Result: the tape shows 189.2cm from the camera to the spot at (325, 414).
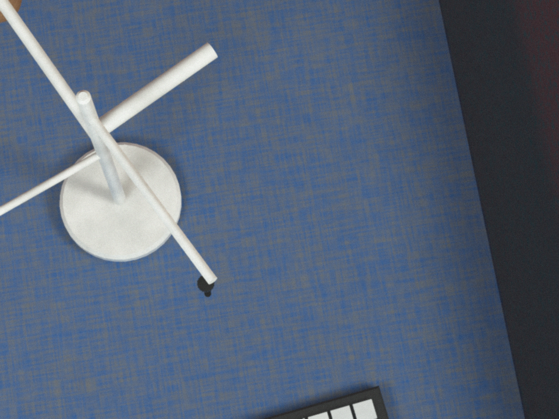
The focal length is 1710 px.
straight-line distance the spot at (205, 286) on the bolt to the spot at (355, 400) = 37.1cm
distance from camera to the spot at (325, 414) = 189.2cm
